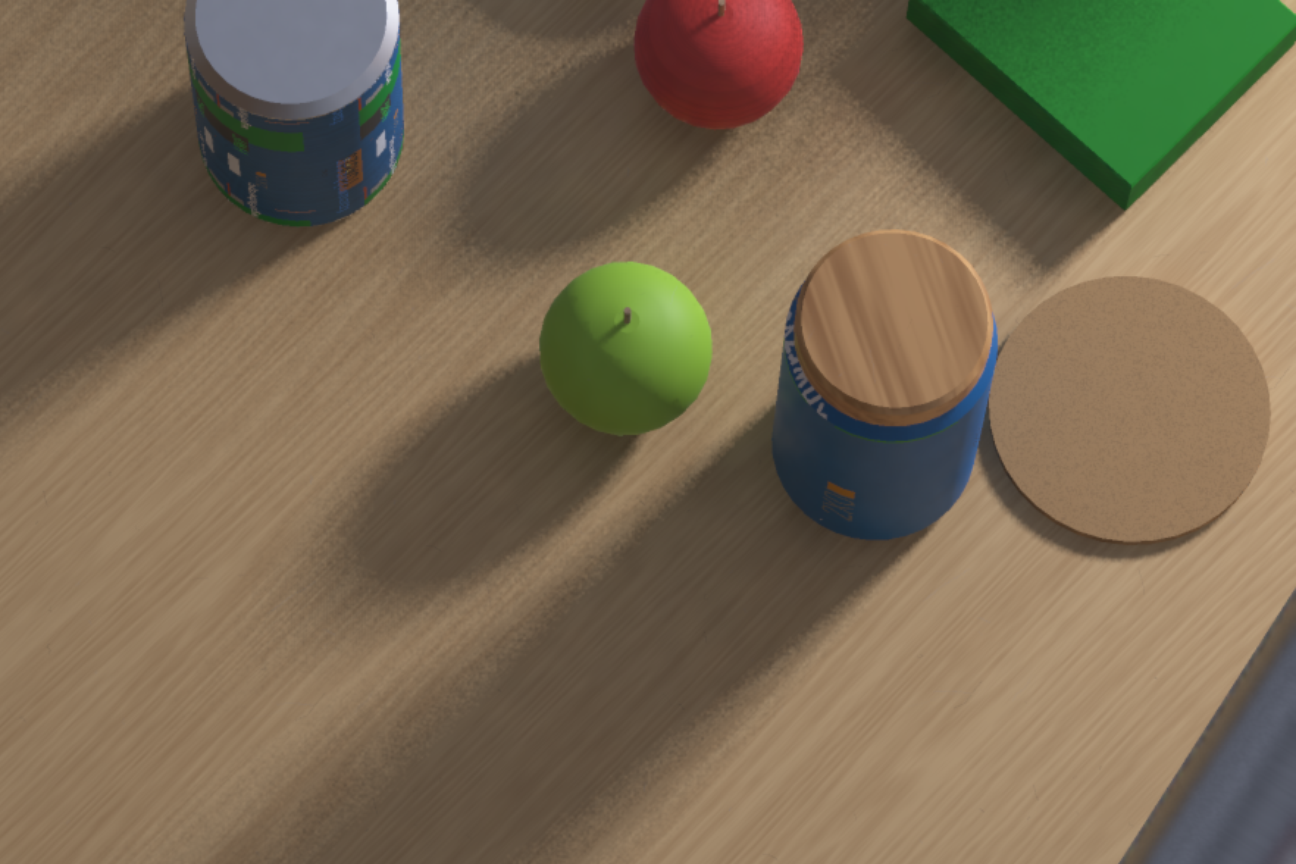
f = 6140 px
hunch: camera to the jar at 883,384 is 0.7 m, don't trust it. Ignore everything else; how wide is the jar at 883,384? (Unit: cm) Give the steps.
Distance ≈ 206.5 cm
Endpoints: (781, 371), (988, 397)
Apparent span = √((988 - 781)² + (397 - 371)²) = 209 px
Physical span = distance · apparent span / focal length = 206.5 · 209 / 6140 = 7.0 cm
